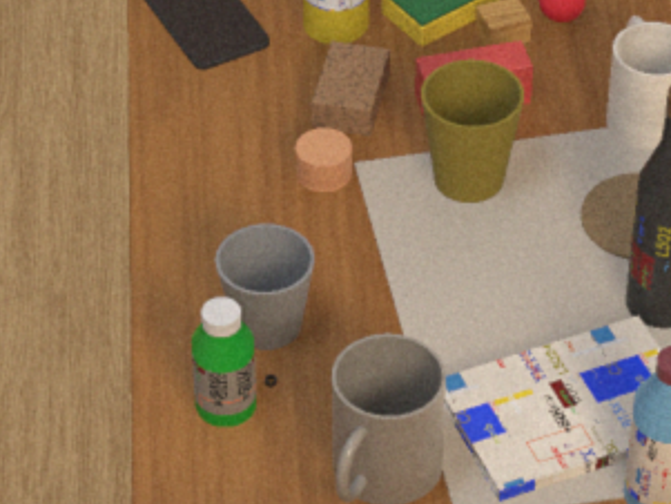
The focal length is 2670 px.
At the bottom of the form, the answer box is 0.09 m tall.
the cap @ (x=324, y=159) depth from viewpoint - 2.29 m.
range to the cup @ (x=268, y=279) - 2.2 m.
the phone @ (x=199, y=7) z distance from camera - 2.47 m.
